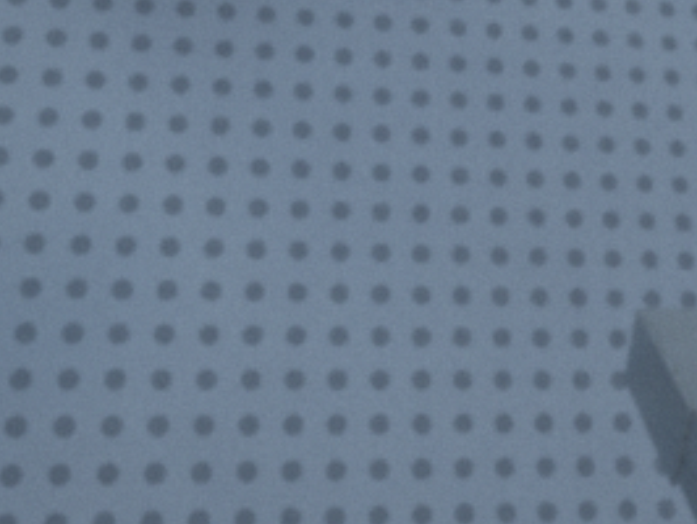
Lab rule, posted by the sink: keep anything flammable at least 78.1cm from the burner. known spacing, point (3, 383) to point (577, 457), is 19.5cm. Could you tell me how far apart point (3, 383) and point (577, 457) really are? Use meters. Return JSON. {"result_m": 0.195}
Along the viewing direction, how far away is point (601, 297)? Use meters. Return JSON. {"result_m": 0.282}
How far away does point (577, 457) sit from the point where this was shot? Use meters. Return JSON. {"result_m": 0.275}
